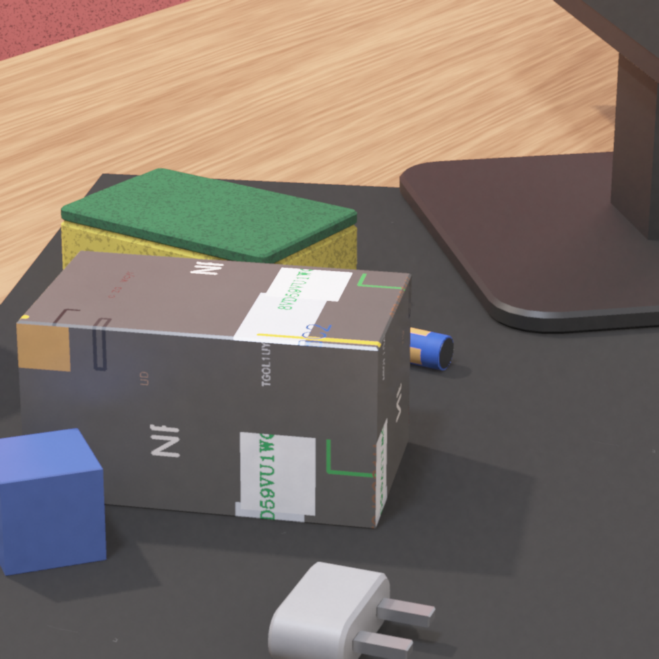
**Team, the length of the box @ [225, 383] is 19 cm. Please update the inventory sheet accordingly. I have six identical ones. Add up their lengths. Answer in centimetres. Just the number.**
114

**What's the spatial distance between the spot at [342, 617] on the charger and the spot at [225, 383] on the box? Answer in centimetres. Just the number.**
15.1

